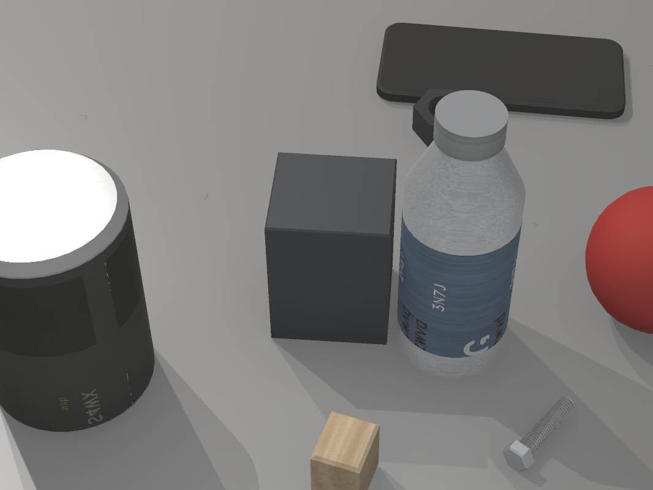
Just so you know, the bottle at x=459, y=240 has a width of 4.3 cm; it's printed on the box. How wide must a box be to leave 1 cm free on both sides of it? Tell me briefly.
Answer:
It works out to 6.3 cm.
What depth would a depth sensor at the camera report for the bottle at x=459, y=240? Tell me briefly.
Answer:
Depth: 44.3 cm.
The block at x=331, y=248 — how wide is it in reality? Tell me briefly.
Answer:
4.8 cm
